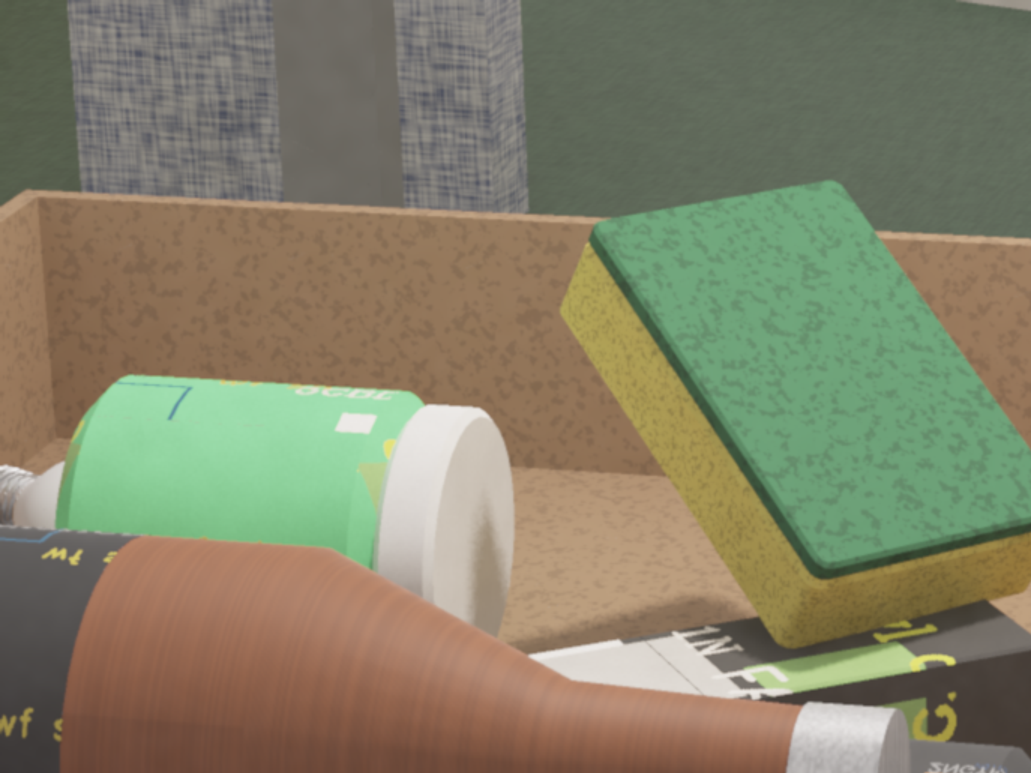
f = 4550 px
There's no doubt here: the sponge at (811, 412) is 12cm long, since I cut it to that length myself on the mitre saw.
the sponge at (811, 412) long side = 12cm
